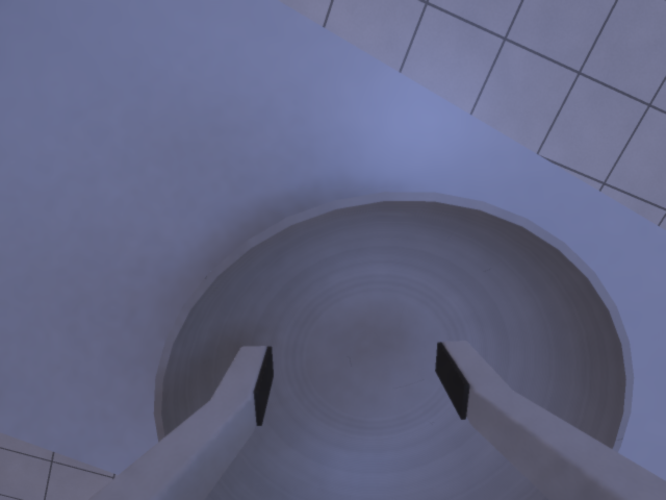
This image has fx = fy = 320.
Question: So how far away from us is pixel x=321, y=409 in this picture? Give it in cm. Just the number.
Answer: 18.5

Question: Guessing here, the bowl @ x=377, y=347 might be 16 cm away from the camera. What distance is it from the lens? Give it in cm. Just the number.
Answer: 17.6

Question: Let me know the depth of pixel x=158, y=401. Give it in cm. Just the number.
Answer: 12.6

